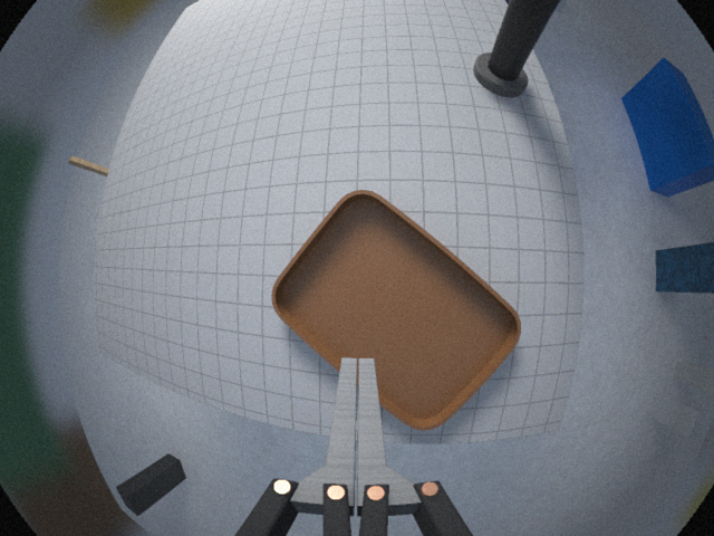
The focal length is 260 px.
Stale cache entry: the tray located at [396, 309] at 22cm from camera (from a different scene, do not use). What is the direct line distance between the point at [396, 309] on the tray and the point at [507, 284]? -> 14.3cm.
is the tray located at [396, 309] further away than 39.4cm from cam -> Nope.
